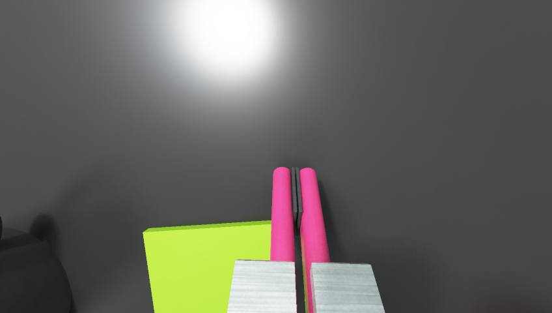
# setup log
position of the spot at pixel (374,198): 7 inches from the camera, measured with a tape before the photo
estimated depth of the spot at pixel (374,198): 7 inches
